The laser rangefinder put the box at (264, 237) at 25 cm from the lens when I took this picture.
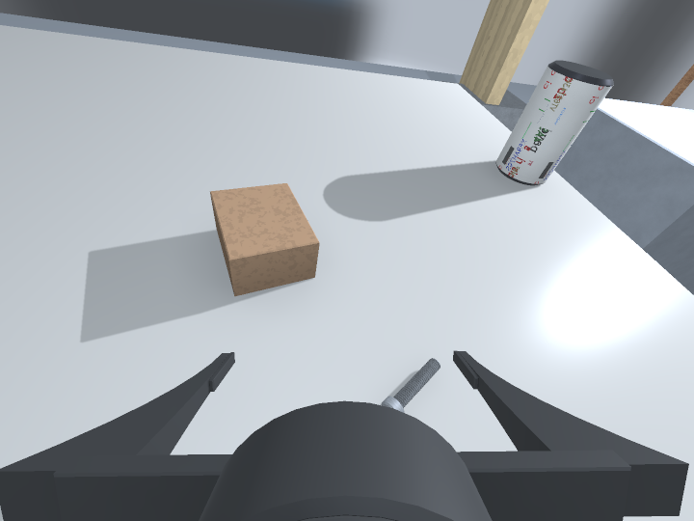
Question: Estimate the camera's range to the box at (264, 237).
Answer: 25 cm.

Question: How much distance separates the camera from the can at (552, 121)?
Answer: 41.5 cm.

